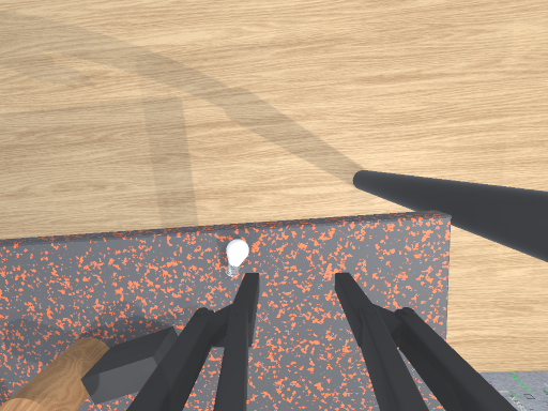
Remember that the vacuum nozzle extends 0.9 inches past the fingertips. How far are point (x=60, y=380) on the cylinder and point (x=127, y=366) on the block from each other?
2.4 inches
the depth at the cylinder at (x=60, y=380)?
9.3 inches
